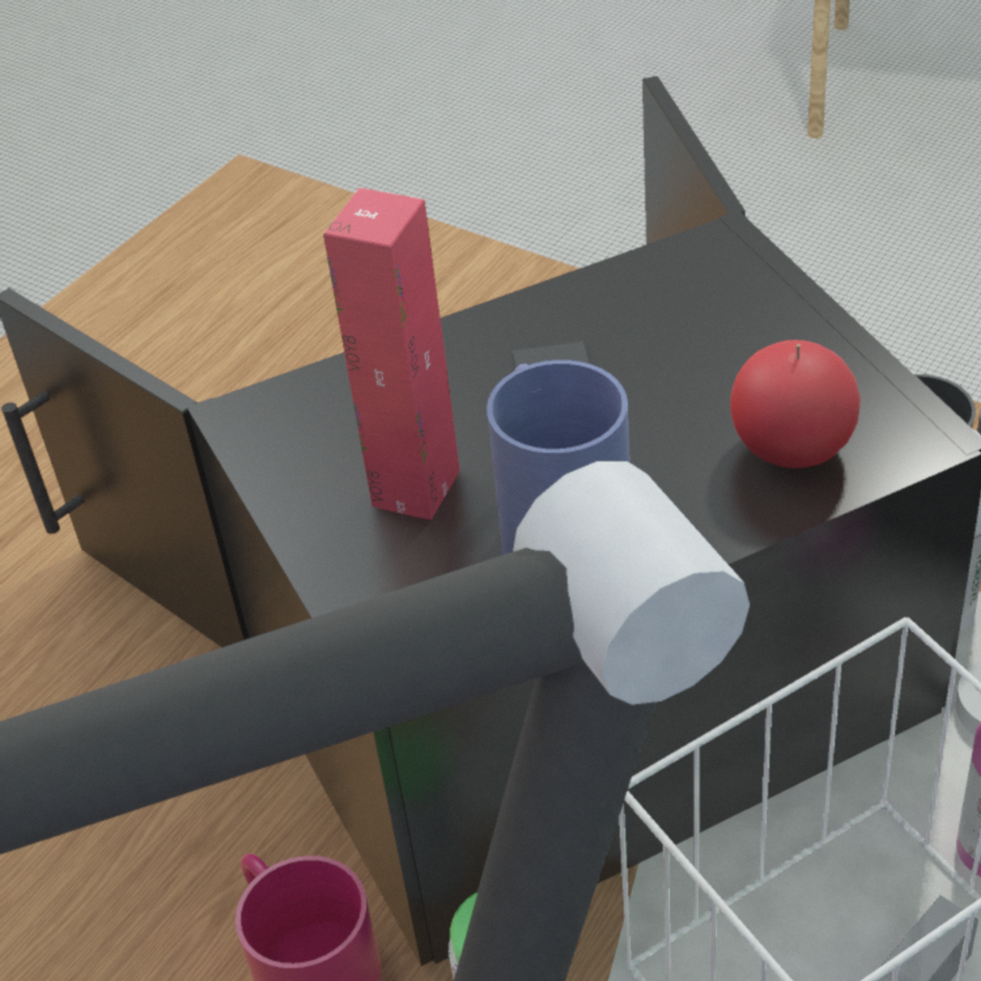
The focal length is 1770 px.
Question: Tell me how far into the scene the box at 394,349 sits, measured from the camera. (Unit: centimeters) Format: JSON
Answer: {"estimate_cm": 99.7}

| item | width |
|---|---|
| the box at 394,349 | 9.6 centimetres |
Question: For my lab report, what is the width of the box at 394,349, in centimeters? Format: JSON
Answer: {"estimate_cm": 9.6}

